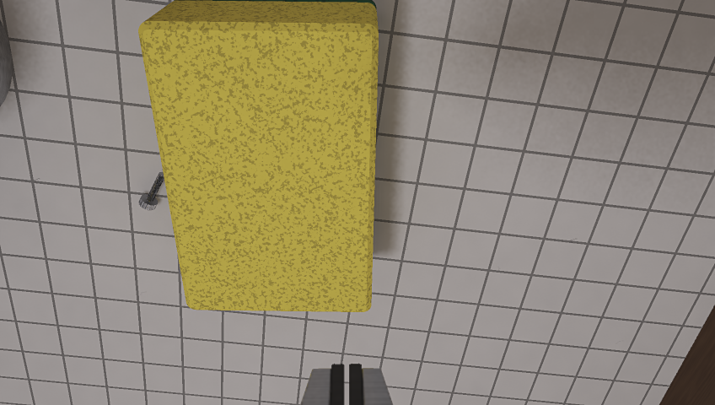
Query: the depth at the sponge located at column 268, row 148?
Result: Its depth is about 0.19 m.
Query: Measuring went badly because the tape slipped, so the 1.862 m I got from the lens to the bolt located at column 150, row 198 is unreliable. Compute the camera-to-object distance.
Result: It's about 0.241 m away.
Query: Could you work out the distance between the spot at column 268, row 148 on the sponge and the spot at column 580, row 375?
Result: 0.206 m or so.
